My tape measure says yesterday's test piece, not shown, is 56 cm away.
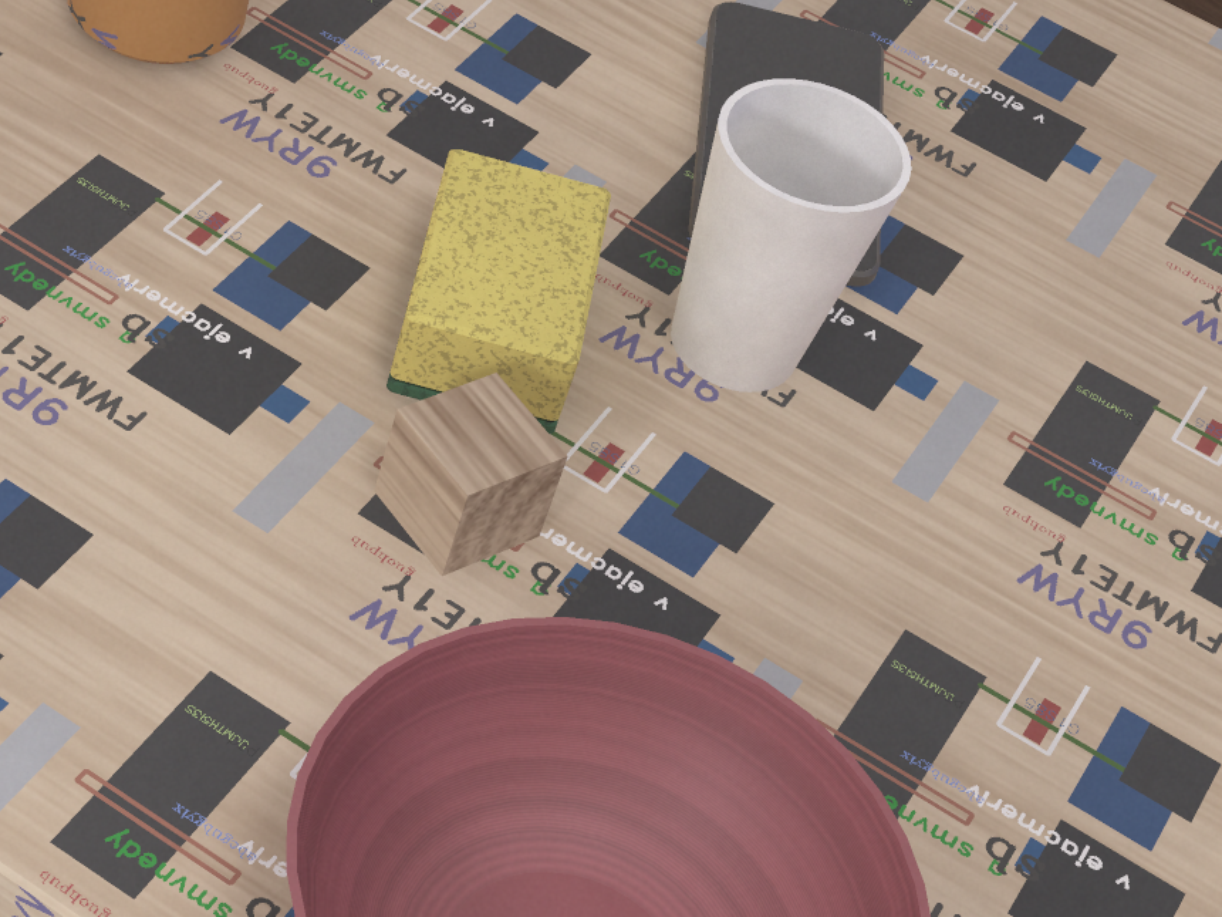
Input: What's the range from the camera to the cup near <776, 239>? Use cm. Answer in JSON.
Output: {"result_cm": 92.3}
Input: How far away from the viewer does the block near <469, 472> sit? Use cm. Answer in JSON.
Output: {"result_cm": 87.8}
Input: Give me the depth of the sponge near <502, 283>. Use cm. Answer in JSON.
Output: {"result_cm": 94.7}
